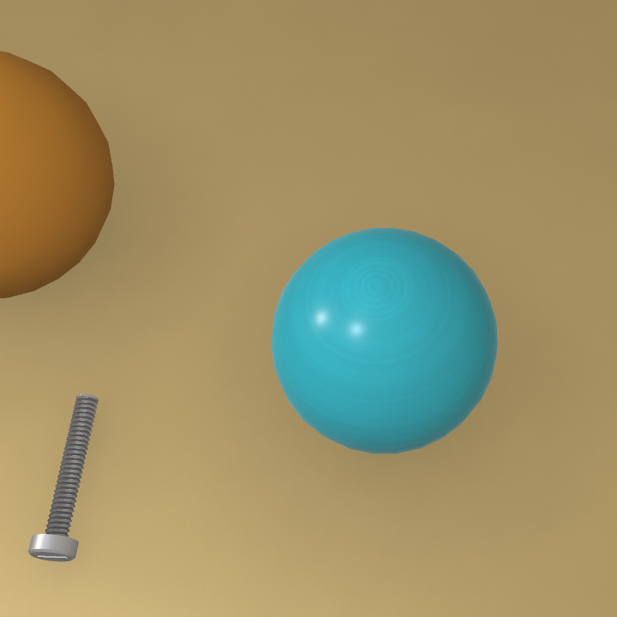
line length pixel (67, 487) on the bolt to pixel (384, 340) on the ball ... 10 cm
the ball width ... 5 cm
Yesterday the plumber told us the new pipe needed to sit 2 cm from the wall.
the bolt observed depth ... 25 cm
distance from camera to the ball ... 22 cm
